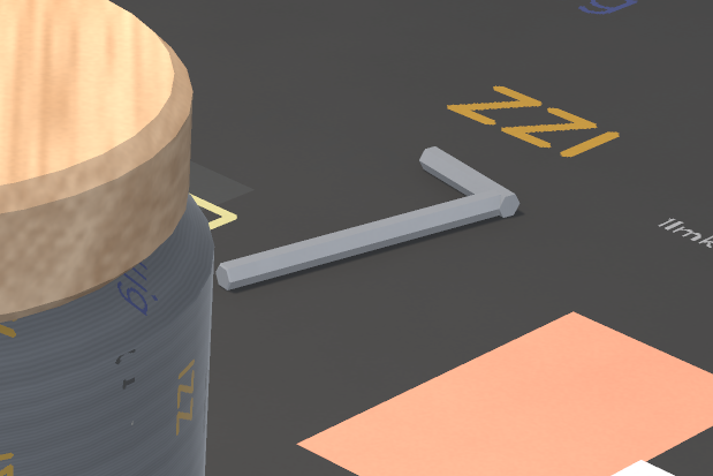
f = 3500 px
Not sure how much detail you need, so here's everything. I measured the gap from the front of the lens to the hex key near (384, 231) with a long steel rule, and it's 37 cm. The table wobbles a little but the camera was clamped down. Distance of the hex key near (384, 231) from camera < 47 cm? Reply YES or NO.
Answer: YES
